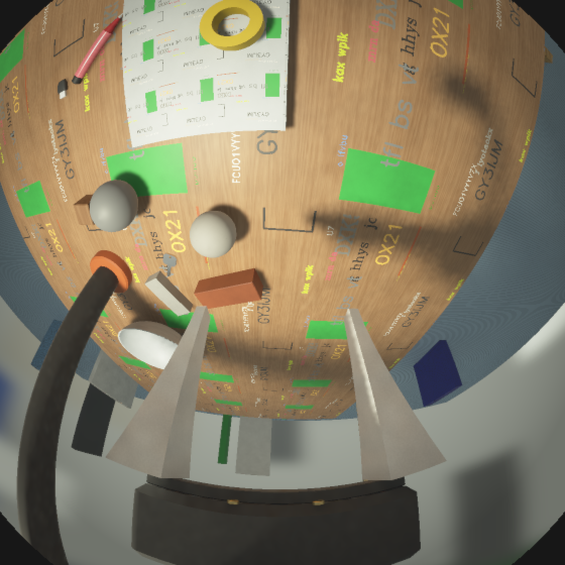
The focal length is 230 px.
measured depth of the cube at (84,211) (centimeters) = 21.6
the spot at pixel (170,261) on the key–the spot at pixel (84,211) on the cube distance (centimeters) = 15.8
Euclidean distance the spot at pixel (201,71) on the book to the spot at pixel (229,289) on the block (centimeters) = 27.4
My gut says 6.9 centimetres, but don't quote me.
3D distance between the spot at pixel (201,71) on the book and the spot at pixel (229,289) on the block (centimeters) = 27.4
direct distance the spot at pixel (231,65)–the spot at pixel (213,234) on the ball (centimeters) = 17.7
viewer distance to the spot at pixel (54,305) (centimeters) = 155.5
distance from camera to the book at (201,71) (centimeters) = 13.4
